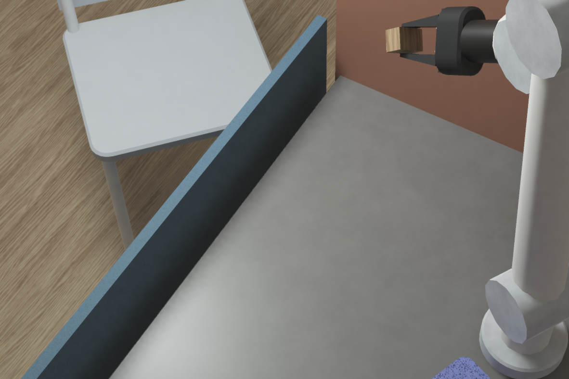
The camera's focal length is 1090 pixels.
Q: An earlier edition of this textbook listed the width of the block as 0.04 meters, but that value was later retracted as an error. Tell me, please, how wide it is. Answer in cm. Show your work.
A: Depth ~ 168.2 cm
Endpoints: (404, 27), (404, 53)
Size in the image = 53 - 27 = 26 px
True size = depth * size in the image / focal length = 168.2 * 26 / 1090 = 4.0 cm
